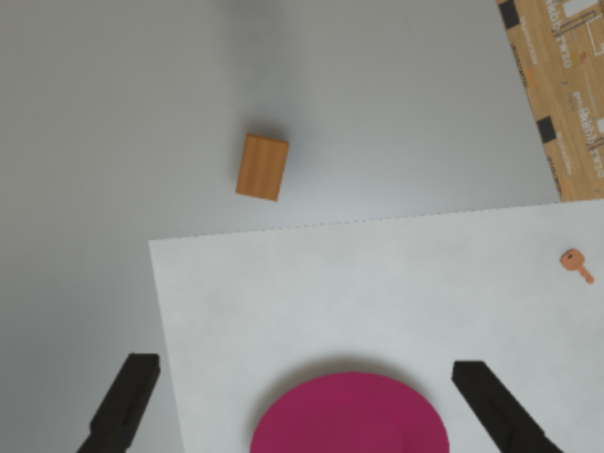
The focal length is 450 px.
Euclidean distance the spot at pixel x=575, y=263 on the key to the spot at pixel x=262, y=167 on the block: 30cm.
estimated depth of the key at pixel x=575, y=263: 43cm.
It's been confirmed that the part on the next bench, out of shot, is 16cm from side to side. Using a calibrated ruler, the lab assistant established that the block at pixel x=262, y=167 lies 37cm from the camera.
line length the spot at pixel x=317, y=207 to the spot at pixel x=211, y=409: 23cm.
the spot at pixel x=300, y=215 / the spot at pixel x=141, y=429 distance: 27cm.
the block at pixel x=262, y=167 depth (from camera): 37cm.
